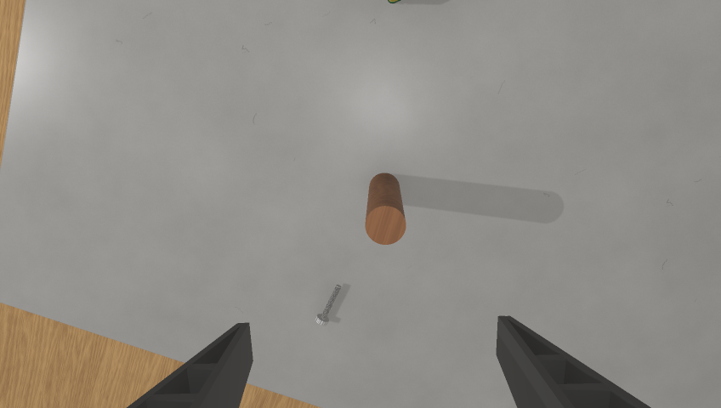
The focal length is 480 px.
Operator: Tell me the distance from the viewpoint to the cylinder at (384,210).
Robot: 23.8 cm
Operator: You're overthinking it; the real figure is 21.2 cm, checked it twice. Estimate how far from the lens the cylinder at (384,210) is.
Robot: 21.2 cm
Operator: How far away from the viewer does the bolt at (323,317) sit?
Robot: 30.4 cm
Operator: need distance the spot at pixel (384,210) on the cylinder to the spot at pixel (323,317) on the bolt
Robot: 12 cm
